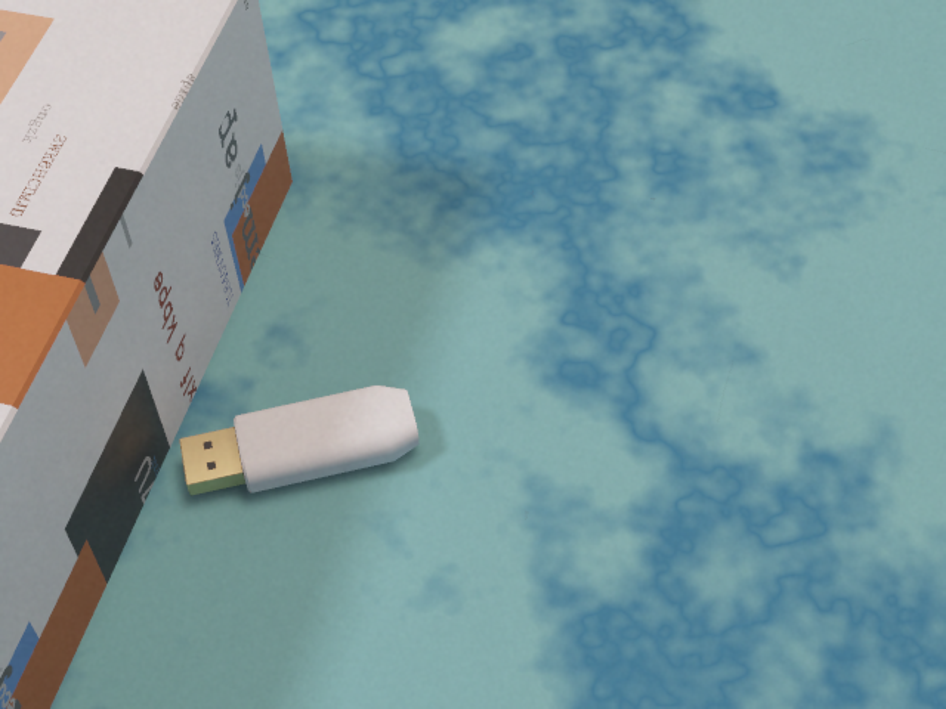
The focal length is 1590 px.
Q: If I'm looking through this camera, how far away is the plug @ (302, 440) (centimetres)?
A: The plug @ (302, 440) sits about 33.1 centimeters away.
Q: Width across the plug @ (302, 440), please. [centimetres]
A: The plug @ (302, 440): about 1.7 centimeters.
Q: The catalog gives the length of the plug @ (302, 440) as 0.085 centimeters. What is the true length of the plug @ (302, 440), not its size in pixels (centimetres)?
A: I think there's been a mix-up: it looks like 4.9 centimeters, not 0.085 centimeters.
